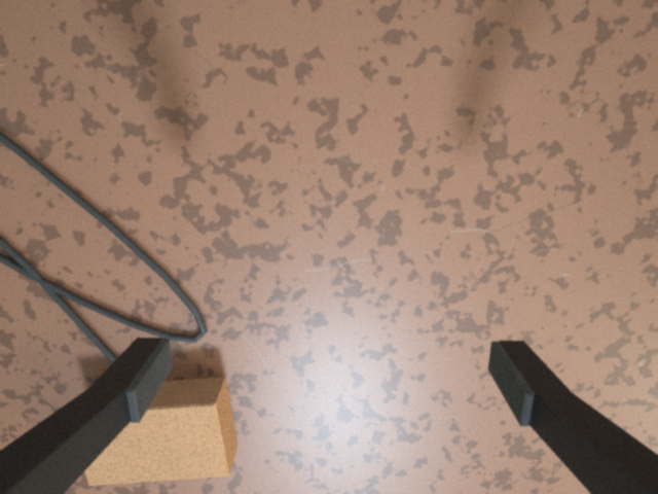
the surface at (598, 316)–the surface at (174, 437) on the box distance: 20.9 cm.
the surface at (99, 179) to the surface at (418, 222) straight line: 14.2 cm.
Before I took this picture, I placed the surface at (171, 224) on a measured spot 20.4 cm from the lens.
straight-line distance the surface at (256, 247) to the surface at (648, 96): 17.7 cm.
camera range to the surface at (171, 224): 20.4 cm.
